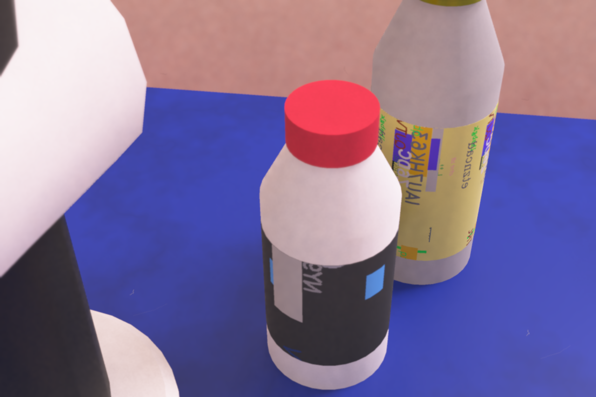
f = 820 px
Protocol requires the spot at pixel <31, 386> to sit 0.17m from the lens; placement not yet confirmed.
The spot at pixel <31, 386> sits 0.22m from the camera.
